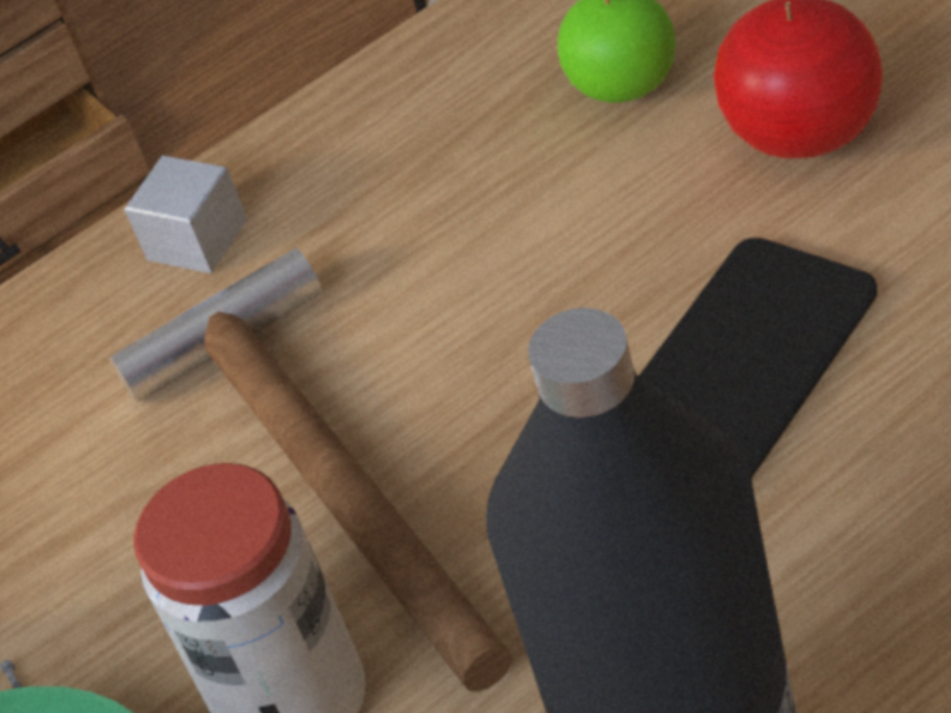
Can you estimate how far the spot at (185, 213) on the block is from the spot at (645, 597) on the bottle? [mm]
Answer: 519 mm.
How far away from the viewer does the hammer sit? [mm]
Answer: 1049 mm.
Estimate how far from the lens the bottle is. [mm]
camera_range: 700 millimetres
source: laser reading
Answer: 700 mm.
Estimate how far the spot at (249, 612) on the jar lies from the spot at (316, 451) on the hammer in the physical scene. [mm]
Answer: 175 mm.
